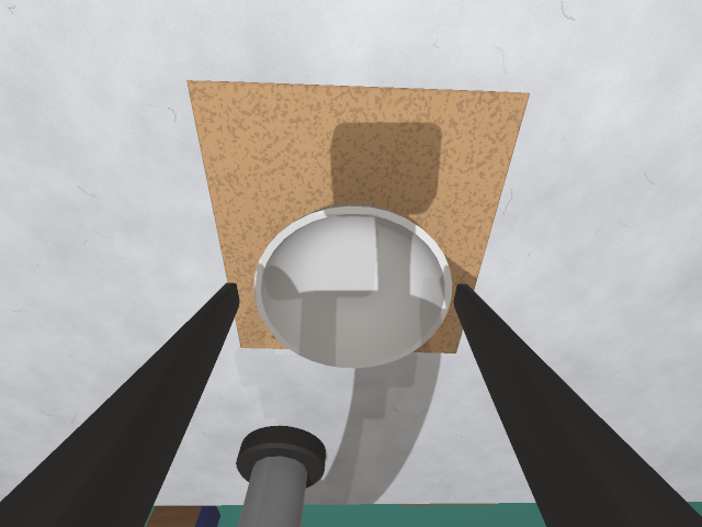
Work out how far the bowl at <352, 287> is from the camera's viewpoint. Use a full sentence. The scene depth at the bowl at <352, 287> is 16 cm.
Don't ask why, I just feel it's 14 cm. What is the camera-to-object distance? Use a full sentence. In camera coordinates, the bowl at <352, 287> has a depth of 16 cm.
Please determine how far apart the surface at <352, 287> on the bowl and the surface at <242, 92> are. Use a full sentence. A straight line from the surface at <352, 287> on the bowl to the surface at <242, 92> would be 10 cm long.
